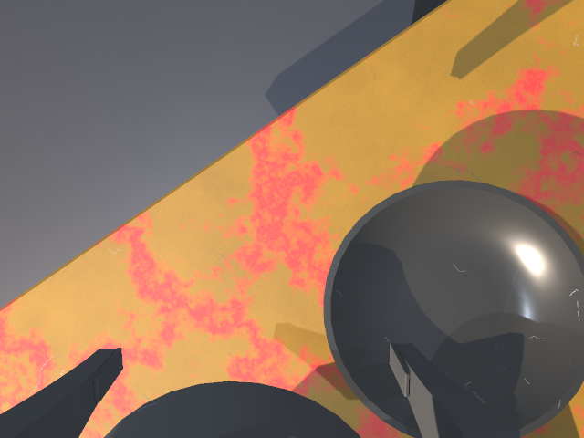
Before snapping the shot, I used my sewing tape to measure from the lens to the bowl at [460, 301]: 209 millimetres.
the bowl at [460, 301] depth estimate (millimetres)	209
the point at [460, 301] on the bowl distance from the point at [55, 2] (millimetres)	1362
